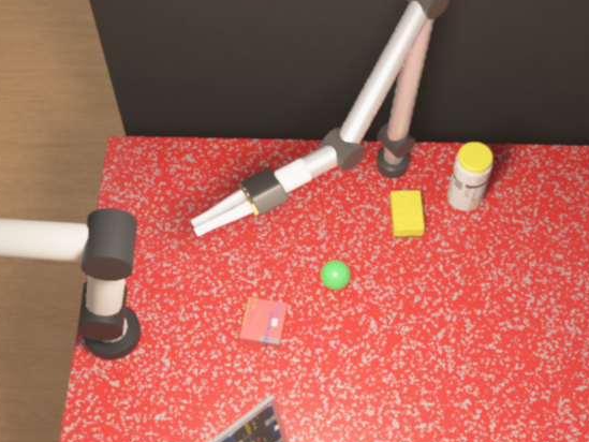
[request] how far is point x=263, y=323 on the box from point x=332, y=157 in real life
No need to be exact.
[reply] approx. 0.4 m
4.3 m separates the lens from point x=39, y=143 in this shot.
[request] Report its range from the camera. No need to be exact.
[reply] 4.3 m
